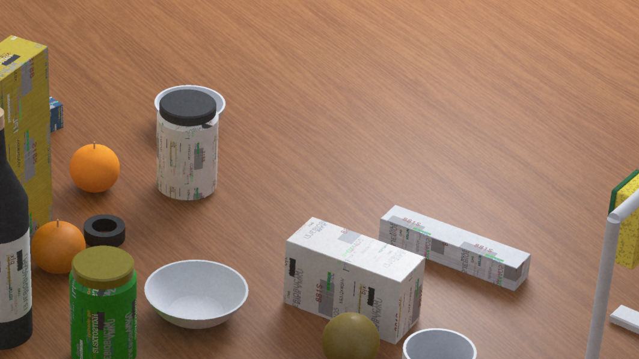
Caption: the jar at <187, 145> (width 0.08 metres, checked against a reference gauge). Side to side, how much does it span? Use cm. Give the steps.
Actual size ~ 8.0 cm (given)
Answer: 8.0 cm
